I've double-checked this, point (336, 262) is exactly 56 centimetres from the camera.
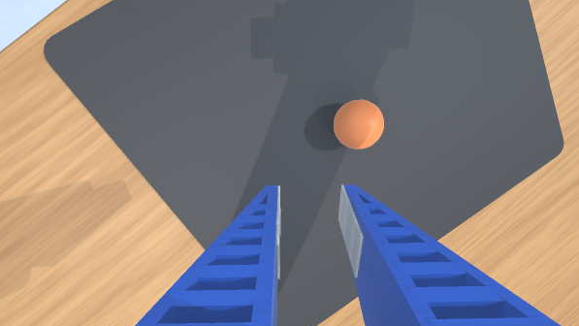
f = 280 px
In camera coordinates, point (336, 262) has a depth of 56 centimetres.
